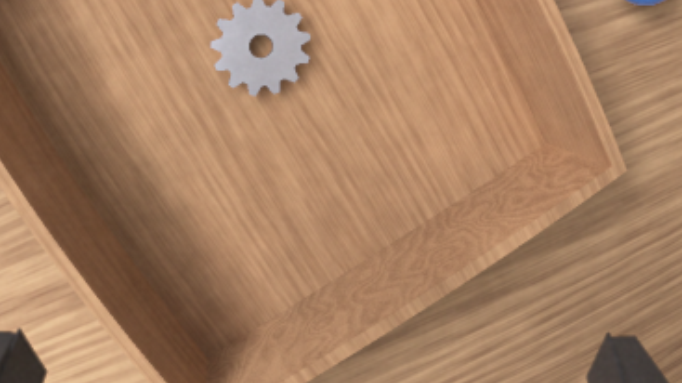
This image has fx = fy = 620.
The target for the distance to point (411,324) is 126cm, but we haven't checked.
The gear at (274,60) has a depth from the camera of 26.4cm.
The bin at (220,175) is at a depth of 27.9cm.
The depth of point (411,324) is 31.8cm.
